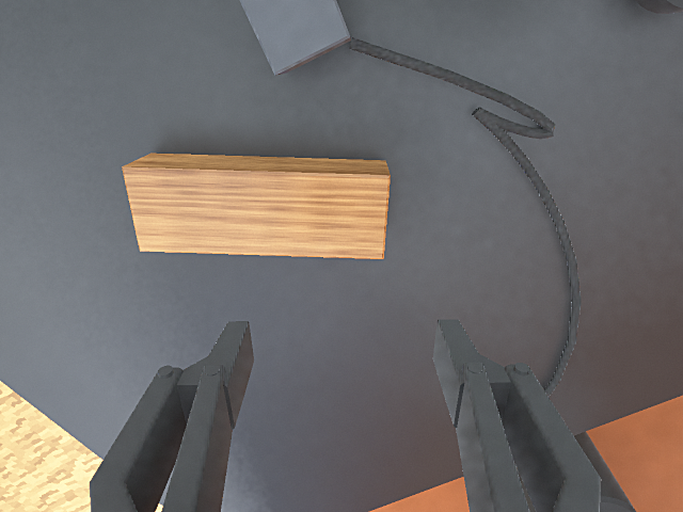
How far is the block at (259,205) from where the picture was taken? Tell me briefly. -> The z-distance from the camera to the block at (259,205) is 0.212 m.
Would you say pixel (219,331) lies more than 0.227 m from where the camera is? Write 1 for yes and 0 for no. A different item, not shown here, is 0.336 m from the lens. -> 1
